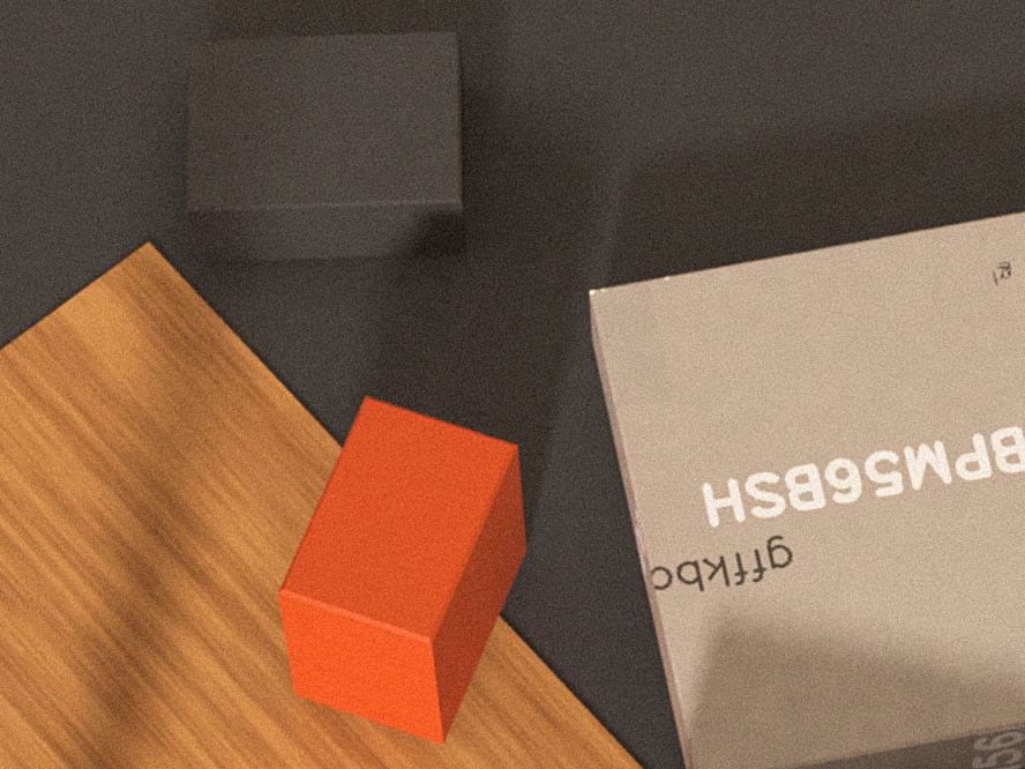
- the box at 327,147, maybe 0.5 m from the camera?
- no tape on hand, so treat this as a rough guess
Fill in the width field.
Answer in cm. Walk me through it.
Distance from the camera ≈ 144.7 cm
Endpoints: (188, 150), (464, 141)
Size in the image = √((464 − 188)² + (150 − 141)²) = 276 px
Focal length ≈ 5660 px
Real size = distance from the camera × size in the image / focal length = 144.7 × 276 / 5660 = 7.1 cm
